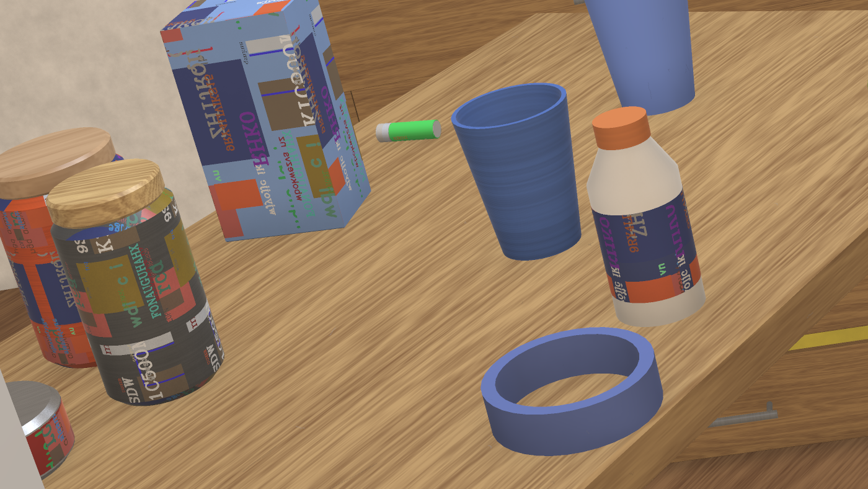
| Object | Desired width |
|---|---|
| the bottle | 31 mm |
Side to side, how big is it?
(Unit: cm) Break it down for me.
Distance ~ 104.6 cm
Edge pixels: (595, 226), (686, 206)
Size in the image = sqrt((686 - 595)**2 + (226 - 206)**2) = 93 px
Focal length ~ 1910 px
True size = distance * size in the image / focal length = 104.6 * 93 / 1910 = 5.1 cm
